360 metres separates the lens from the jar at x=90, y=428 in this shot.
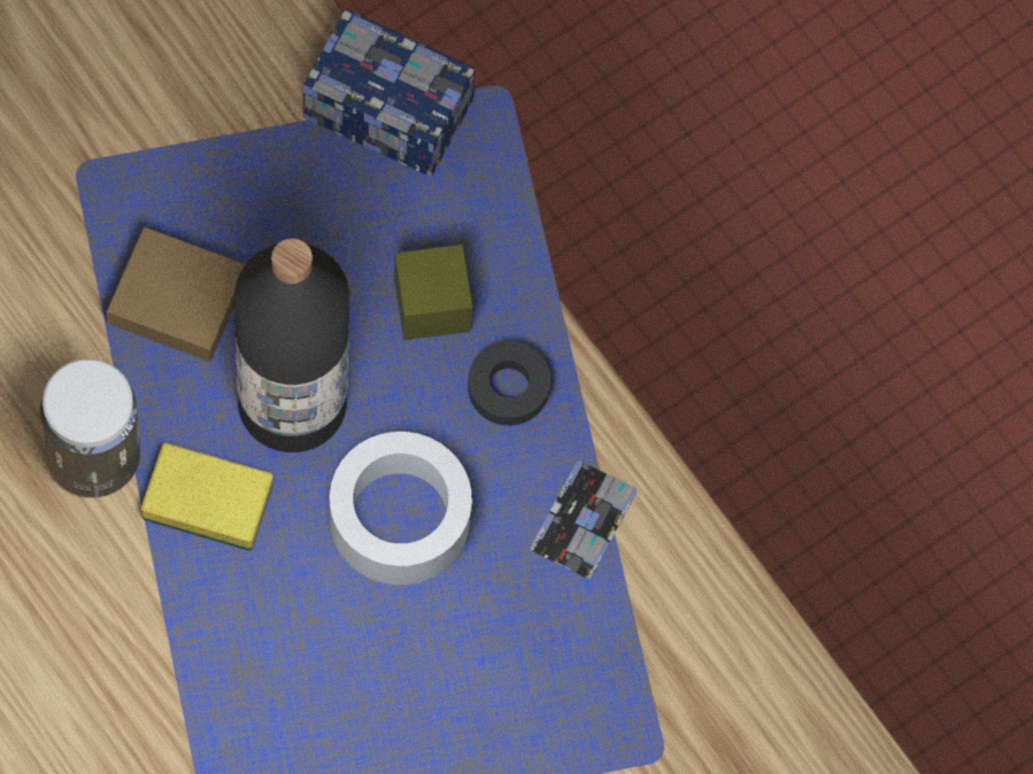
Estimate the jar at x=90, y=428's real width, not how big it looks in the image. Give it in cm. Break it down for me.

360 metres can't be right, so I'll go by the picture.
Distance ~ 409.4 cm
Edge pixels: (43, 432), (137, 424)
Span in the image = sqrt((137 - 43)**2 + (432 - 424)**2) = 94 px
Focal length ~ 5250 px
Physical span = distance * span in the image / focal length = 409.4 * 94 / 5250 = 7.3 cm
